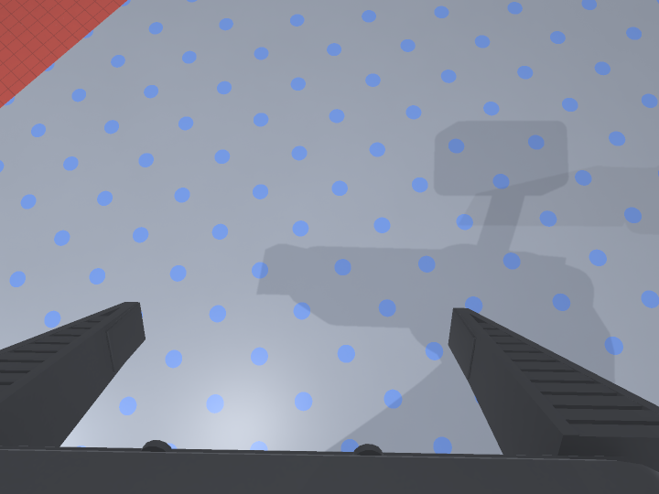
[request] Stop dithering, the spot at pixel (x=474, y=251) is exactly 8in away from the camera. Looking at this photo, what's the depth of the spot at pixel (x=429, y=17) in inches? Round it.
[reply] The depth is 9in.
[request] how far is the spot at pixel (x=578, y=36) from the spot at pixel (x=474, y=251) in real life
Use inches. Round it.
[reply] I get 6in.
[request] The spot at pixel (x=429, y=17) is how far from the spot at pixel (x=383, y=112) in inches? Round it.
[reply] 3in
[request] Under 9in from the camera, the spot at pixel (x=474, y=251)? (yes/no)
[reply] yes
